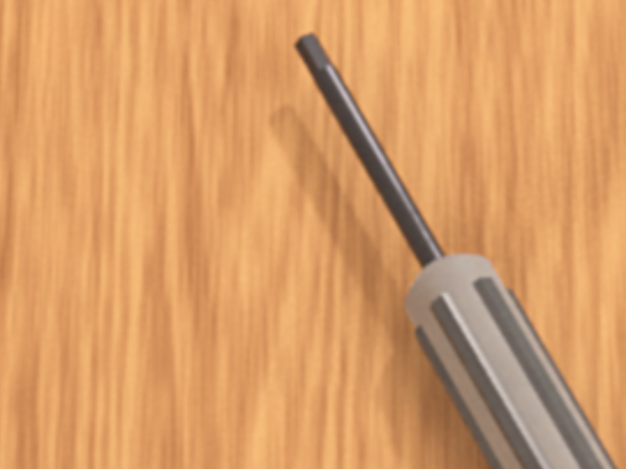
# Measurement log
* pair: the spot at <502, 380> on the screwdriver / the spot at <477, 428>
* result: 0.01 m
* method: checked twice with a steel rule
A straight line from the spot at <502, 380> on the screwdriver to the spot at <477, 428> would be 0.01 m long.
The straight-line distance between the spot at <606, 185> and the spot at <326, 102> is 0.05 m.
